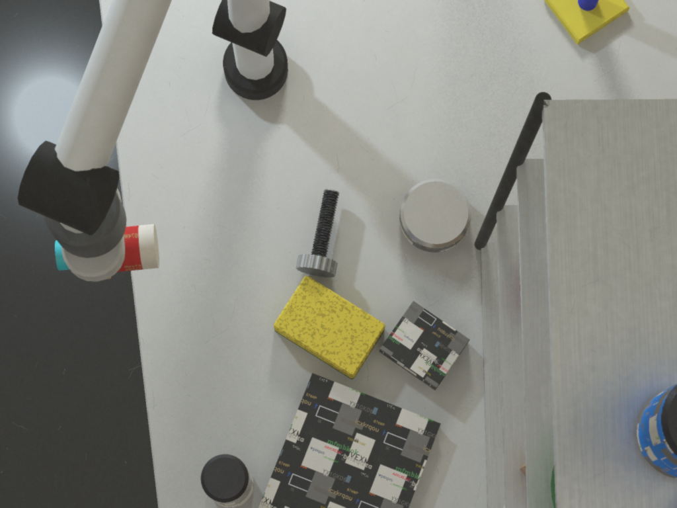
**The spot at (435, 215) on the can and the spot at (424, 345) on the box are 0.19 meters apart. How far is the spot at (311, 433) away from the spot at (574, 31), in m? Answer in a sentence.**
I get 0.72 meters.

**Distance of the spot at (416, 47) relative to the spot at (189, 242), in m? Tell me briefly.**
0.45 meters

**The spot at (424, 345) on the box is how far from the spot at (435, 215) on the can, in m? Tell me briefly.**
Based on your figure, 0.19 meters.

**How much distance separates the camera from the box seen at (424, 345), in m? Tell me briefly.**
2.37 meters from the camera.

